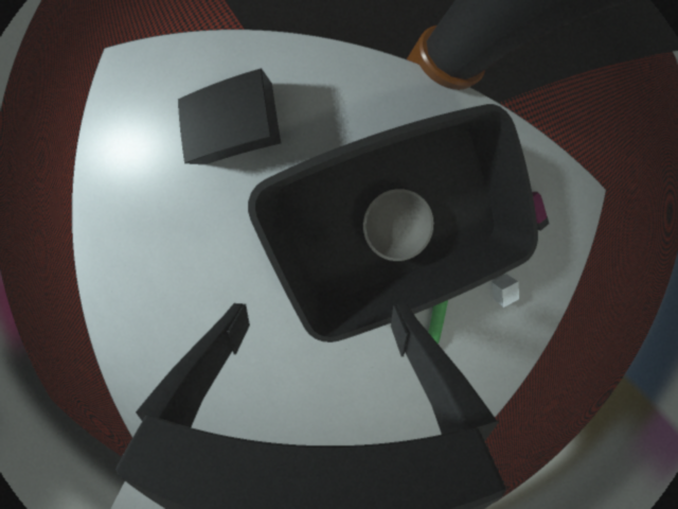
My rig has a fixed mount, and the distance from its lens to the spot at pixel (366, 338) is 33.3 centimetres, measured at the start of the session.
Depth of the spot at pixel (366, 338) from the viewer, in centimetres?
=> 33.3 centimetres.
